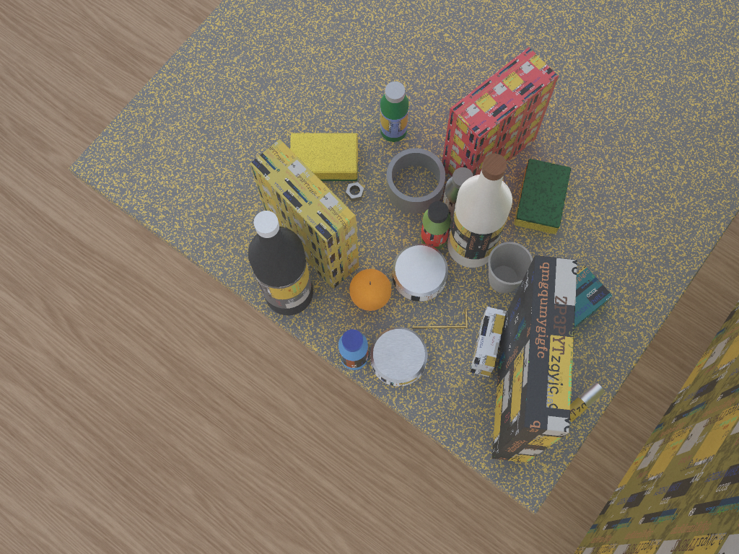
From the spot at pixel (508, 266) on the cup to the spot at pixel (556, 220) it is 0.102 m.
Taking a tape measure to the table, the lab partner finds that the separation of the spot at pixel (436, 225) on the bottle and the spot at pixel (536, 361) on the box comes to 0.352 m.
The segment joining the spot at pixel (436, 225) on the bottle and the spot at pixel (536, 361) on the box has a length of 0.352 m.
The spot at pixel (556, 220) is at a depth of 1.418 m.
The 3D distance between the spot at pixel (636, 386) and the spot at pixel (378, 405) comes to 0.608 m.
